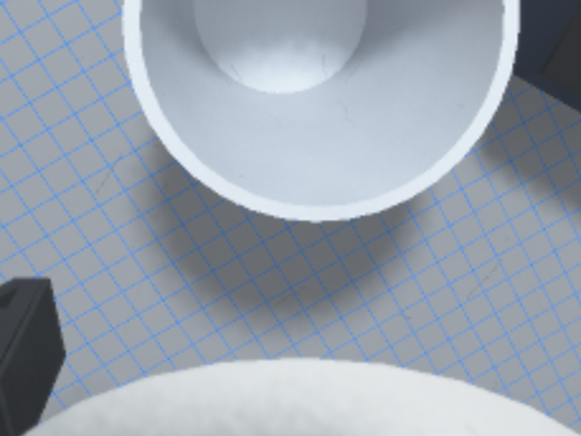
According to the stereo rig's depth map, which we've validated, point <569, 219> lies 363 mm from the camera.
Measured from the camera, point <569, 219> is 363 mm away.
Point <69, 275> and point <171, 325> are 46 mm apart.
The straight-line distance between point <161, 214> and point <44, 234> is 45 mm.
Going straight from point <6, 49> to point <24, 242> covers 74 mm.
